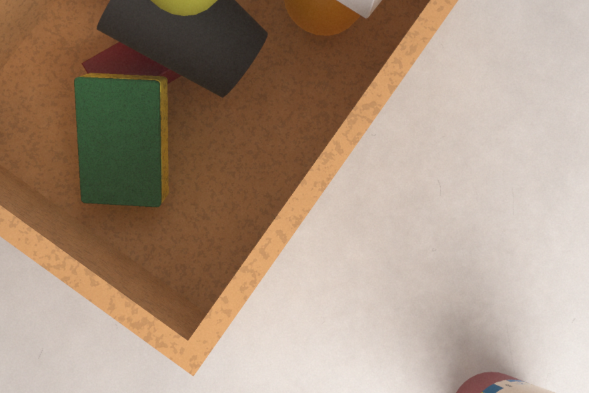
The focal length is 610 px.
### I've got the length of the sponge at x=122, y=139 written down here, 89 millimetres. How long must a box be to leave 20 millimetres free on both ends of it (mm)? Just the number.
129

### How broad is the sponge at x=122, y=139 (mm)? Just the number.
60

